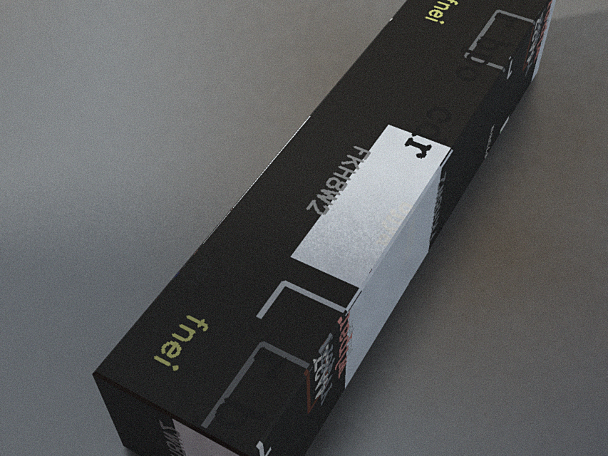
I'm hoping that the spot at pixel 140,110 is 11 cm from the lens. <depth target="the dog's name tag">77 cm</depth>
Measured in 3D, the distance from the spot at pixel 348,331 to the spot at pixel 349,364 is 1.9 cm.
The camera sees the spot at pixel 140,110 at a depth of 31.2 cm.
